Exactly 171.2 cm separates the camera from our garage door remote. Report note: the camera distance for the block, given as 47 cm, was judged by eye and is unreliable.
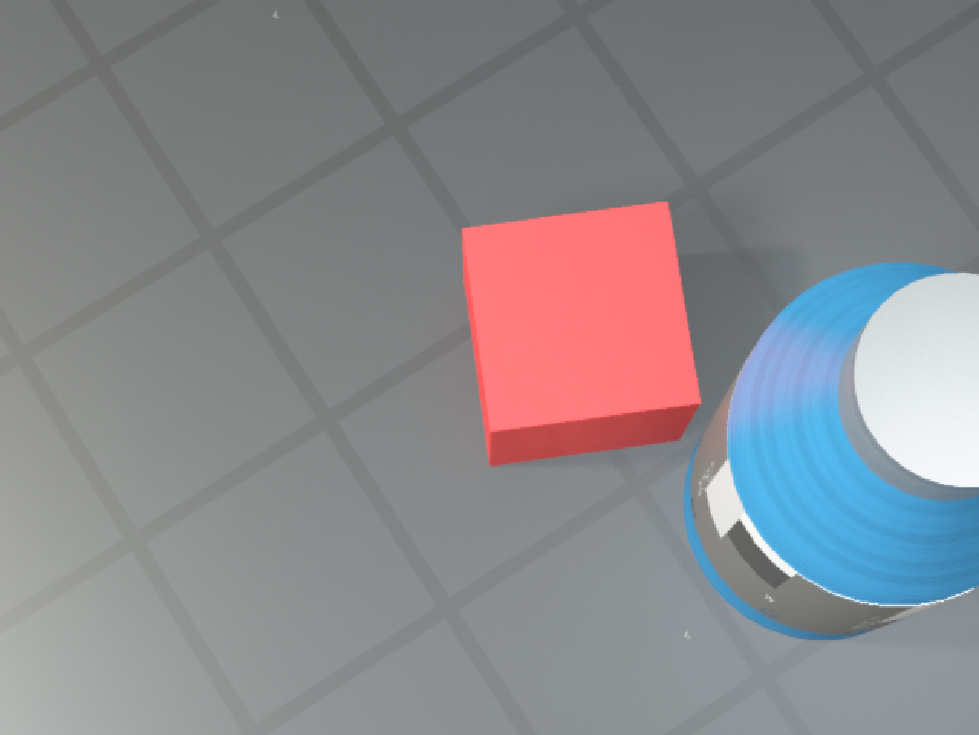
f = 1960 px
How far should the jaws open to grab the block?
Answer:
Approx. 3.8 cm.
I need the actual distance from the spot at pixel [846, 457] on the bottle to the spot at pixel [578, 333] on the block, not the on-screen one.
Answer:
Approx. 8.1 cm.
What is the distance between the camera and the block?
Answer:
Approx. 35.4 cm.
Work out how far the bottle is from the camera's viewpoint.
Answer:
Approx. 28.4 cm.
